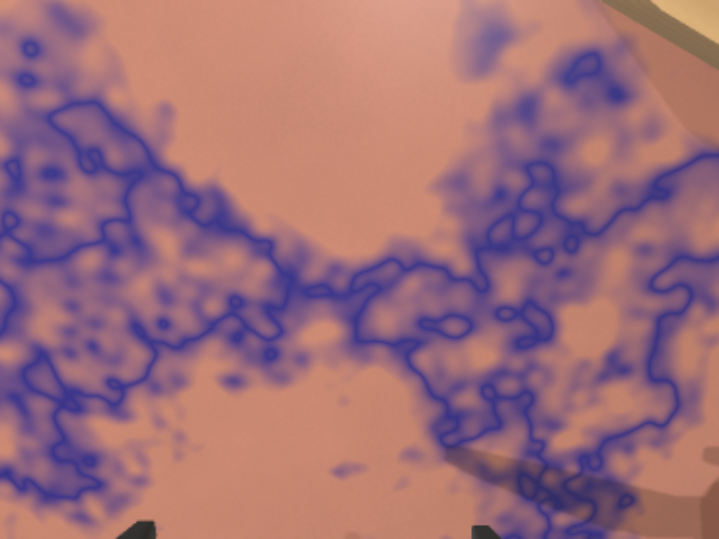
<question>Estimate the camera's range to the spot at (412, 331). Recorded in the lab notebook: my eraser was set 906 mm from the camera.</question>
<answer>Roughly 197 mm.</answer>
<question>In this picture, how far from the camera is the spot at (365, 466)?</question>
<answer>Depth: 211 mm.</answer>
